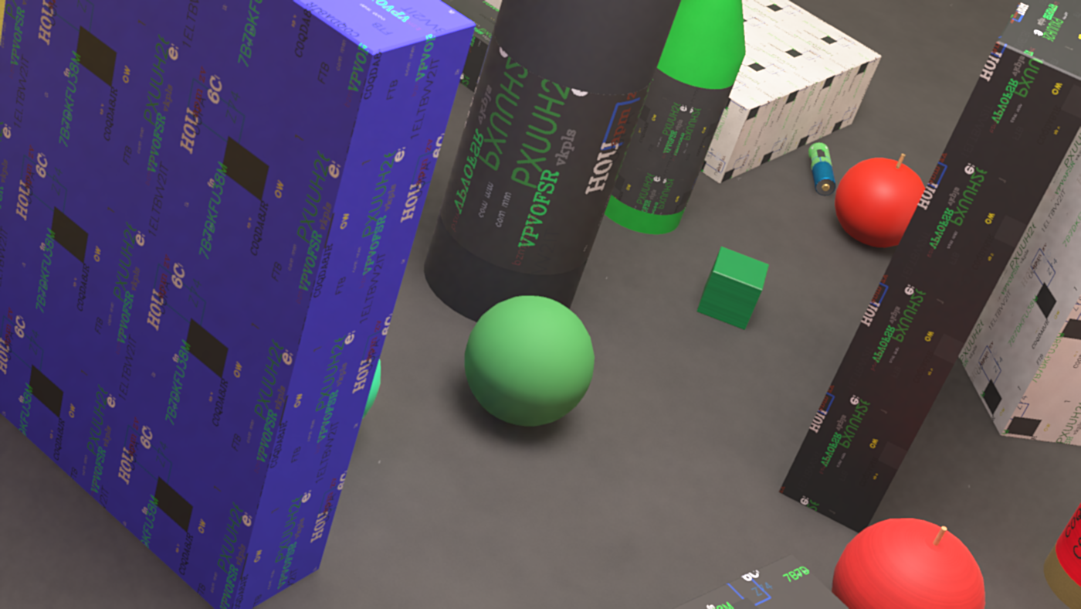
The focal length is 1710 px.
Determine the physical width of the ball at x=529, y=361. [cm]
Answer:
6.5
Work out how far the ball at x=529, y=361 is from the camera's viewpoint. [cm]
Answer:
84.4
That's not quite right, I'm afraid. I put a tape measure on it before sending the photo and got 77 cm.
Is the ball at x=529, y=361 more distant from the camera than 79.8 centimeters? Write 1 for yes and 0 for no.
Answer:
0
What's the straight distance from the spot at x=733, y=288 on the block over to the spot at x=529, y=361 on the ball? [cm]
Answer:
18.7
